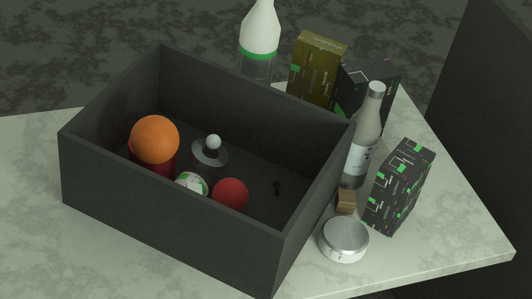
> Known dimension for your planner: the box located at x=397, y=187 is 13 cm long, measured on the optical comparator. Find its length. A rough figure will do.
13 cm
